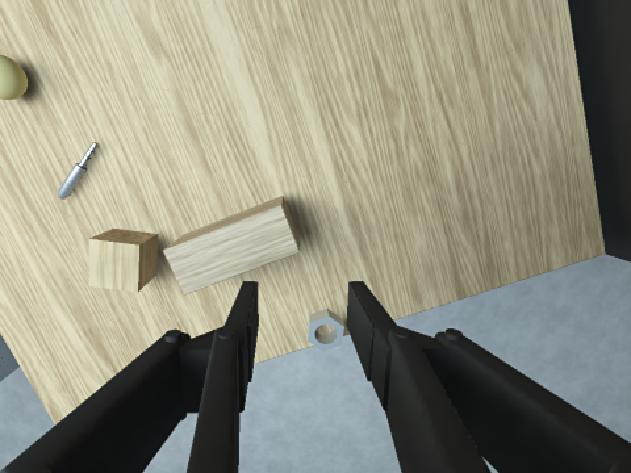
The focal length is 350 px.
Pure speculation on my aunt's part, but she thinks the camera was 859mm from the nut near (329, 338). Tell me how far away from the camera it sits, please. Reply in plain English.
Seen from the camera, the nut near (329, 338) lies at a depth of 408mm.
